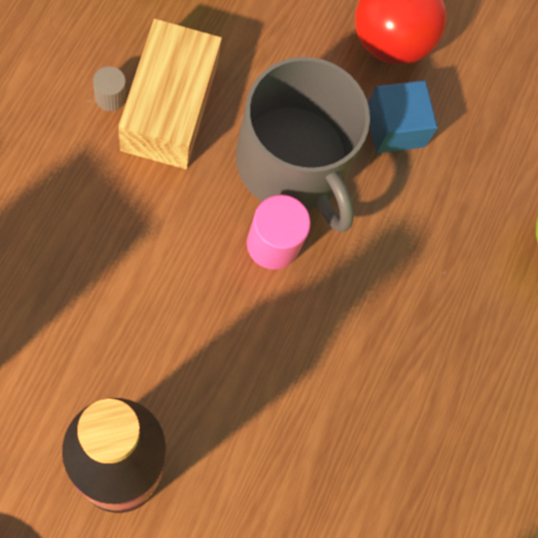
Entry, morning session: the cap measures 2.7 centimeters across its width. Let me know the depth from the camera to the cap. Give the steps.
Actual size ≈ 2.7 cm (as stated)
Edges: (94, 88), (125, 88)
Apparent size = 125 - 94 = 31 px
Focal length ≈ 1000 px
Distance from the camera = focal length · actual size / apparent size = 1000 · 2.7 / 31 = 87.1 cm
